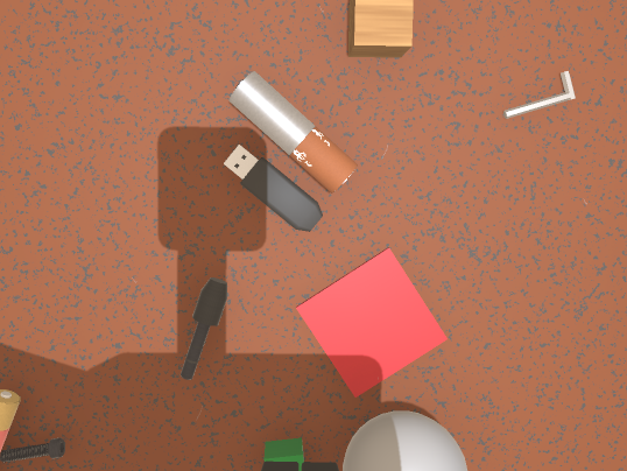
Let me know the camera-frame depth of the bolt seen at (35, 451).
roughly 28.7 cm
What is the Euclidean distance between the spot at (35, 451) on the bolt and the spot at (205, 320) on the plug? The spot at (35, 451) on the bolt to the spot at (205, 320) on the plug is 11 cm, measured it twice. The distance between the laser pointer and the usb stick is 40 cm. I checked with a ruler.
11 cm
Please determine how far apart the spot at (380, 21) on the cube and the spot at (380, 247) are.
roughly 10.7 cm
